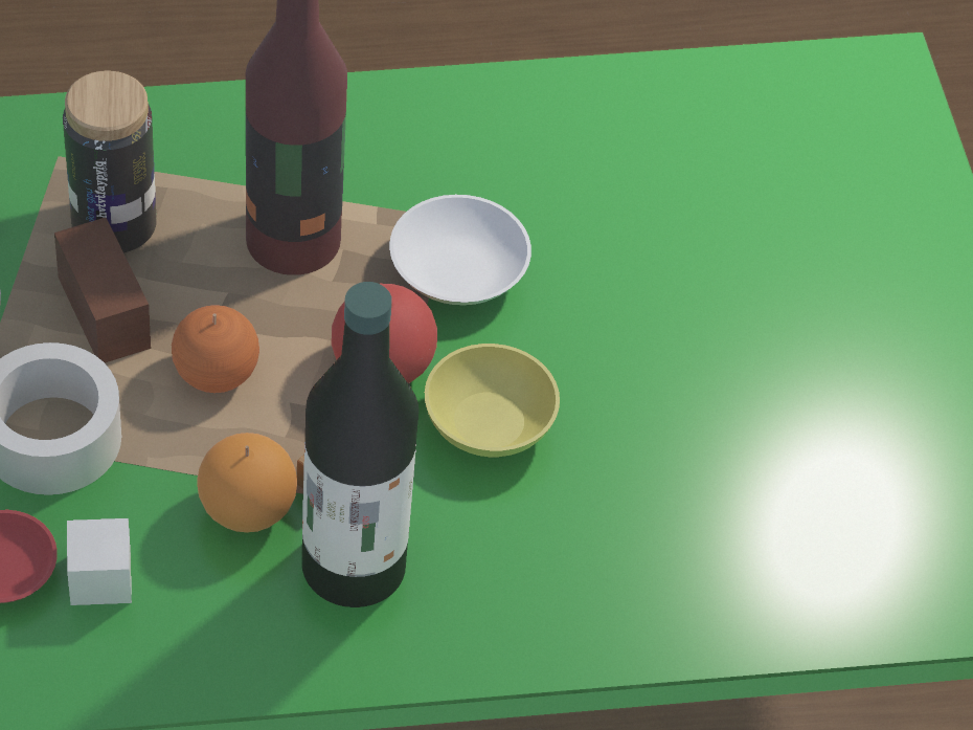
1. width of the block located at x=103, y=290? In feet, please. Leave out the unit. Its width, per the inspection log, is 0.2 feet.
0.2
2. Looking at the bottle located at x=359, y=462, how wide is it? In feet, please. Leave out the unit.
0.3
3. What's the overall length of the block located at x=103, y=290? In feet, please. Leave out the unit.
0.4
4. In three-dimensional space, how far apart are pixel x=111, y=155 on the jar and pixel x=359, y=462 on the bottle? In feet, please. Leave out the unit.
1.4
